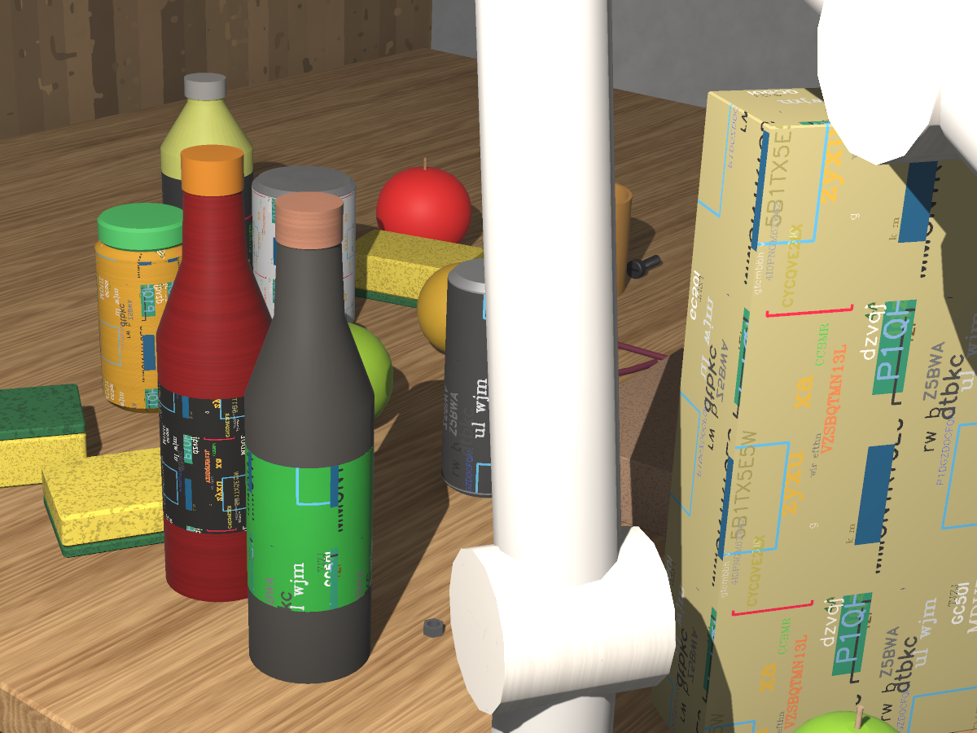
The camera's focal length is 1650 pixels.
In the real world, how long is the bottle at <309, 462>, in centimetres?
23.6
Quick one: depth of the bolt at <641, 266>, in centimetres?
132.9
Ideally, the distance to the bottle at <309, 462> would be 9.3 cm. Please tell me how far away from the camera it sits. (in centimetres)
74.2
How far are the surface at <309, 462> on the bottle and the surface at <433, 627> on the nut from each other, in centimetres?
13.5
